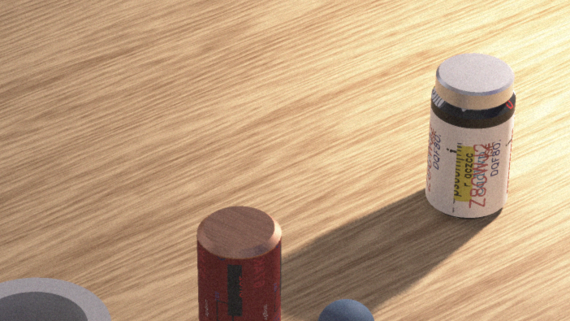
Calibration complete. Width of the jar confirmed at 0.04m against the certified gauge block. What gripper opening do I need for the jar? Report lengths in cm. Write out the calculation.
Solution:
True span = 4.0 cm, as given
There's nothing to calculate: the width is 4.0 cm.
